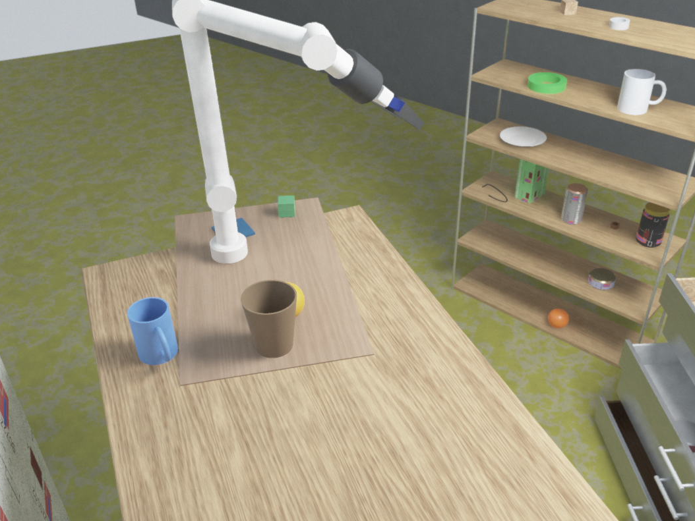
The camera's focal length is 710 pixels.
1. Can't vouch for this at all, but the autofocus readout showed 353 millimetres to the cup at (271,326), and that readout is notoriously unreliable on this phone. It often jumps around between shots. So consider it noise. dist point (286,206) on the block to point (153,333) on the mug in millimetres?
478 millimetres.
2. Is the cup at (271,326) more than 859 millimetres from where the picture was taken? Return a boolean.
True
